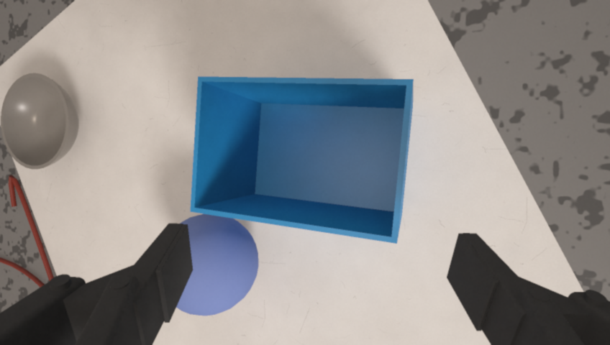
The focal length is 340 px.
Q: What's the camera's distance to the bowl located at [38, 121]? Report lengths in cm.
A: Close to 31.2 cm.
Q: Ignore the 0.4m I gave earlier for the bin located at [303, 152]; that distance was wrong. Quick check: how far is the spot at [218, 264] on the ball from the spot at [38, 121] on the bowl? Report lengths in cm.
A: Roughly 24.8 cm.
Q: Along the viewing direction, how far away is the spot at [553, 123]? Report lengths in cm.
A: About 19.4 cm.
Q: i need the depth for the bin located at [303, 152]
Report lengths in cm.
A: Approximately 23.7 cm.
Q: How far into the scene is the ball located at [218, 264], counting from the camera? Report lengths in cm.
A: Roughly 19.9 cm.
